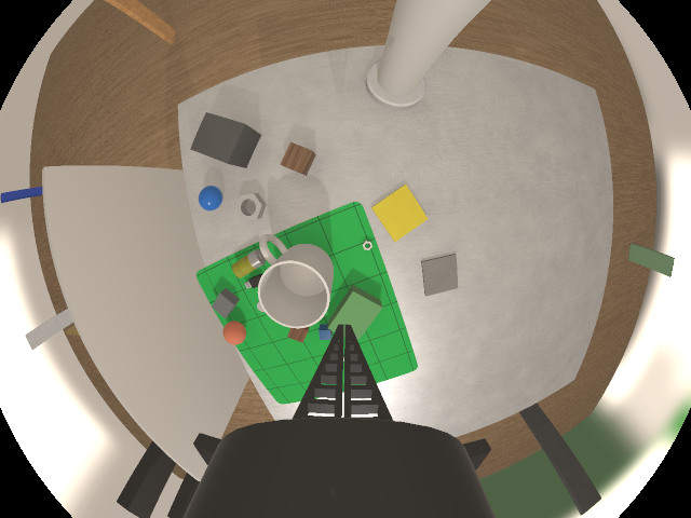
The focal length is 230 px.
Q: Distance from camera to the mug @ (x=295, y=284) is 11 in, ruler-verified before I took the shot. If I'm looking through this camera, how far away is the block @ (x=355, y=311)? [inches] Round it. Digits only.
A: 11
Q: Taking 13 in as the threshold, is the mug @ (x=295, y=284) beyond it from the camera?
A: No.
